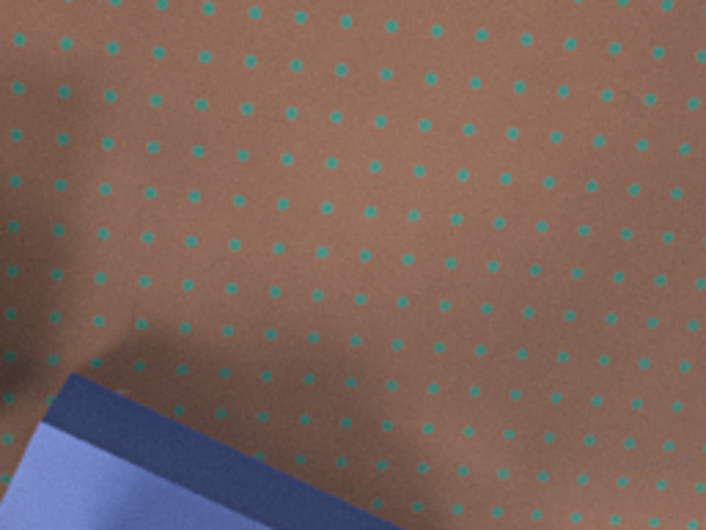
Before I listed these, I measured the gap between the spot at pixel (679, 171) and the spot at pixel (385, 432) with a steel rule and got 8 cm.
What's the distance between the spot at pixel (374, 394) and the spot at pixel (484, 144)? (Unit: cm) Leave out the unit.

5.5

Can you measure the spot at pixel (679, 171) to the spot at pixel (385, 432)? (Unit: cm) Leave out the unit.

8

